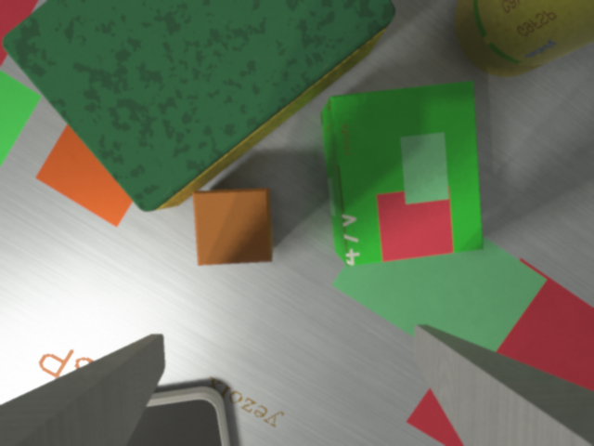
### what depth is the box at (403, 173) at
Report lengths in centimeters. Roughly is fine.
13

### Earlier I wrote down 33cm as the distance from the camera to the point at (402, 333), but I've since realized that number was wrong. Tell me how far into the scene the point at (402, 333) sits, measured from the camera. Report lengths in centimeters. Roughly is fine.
17

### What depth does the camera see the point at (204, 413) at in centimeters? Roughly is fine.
16

